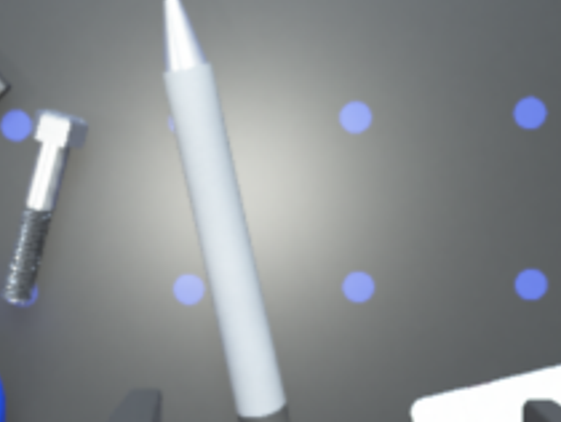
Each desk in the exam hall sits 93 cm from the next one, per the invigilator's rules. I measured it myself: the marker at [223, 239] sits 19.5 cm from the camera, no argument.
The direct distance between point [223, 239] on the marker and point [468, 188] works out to 6.6 cm.
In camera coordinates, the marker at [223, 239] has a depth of 19.5 cm.
